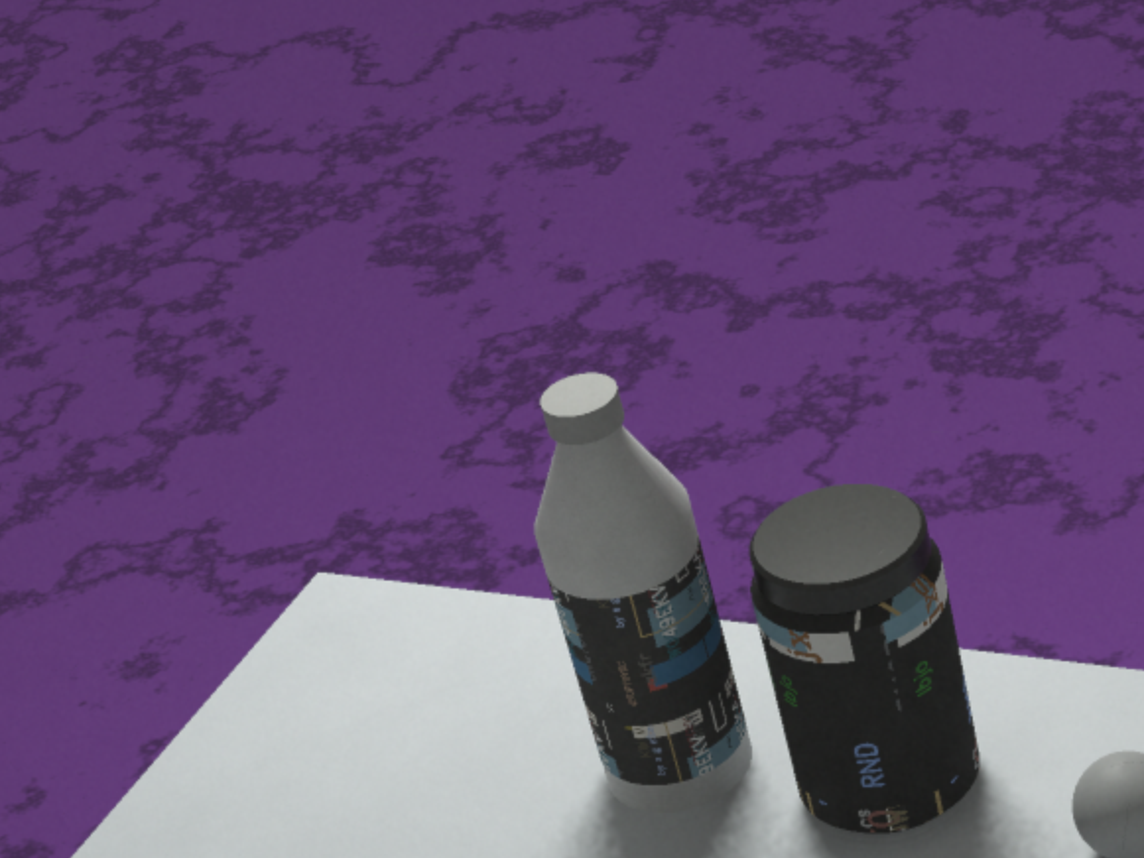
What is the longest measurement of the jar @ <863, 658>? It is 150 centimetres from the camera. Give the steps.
Depth = 150.0 cm (from the question)
Edges: (824, 489), (907, 830)
Size in pixels = √((907 - 824)² + (830 - 489)²) = 351 px
Focal length ≈ 3010 px
Real size = depth × size in pixels / focal length = 150.0 × 351 / 3010 = 17.5 cm
